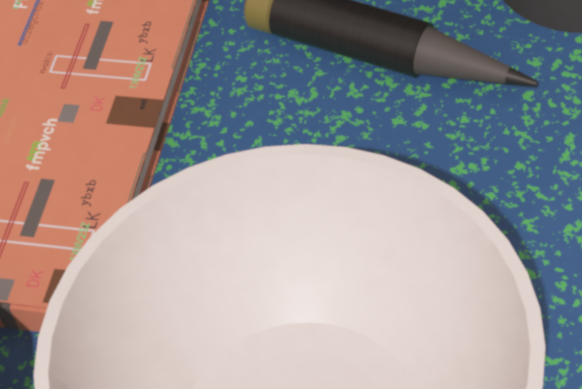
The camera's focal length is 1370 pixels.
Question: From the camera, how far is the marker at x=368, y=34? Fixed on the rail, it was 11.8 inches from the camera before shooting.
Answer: 11.8 inches.

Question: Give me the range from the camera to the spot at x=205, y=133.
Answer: 11.9 inches.

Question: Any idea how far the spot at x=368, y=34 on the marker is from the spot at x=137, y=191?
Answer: 2.4 inches.

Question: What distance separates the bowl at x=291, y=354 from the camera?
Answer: 10.3 inches.

